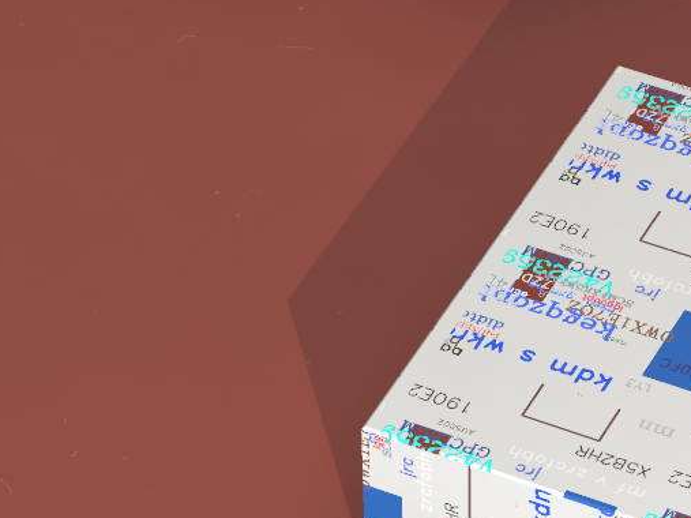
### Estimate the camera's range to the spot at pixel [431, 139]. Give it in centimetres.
Around 154 centimetres.

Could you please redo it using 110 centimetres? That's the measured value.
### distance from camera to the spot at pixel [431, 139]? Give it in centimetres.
110 centimetres.

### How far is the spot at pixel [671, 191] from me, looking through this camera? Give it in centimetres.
Around 103 centimetres.

